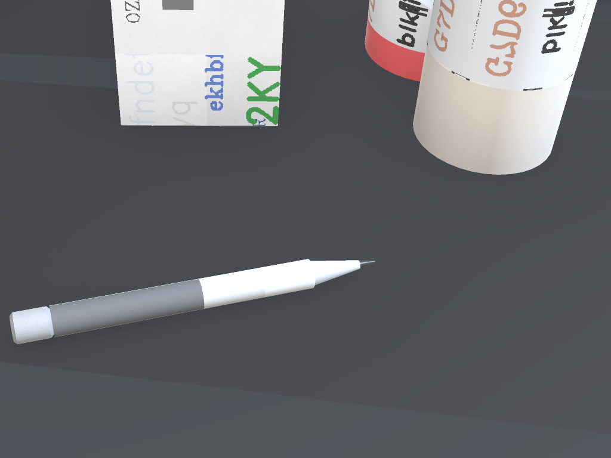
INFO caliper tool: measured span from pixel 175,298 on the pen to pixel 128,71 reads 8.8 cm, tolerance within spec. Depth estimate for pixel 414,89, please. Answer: ~32.5 cm.
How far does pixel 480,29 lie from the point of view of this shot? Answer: ~26 cm.
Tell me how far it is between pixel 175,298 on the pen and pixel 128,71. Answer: 8.8 cm.
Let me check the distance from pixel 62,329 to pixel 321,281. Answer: ~6.8 cm.
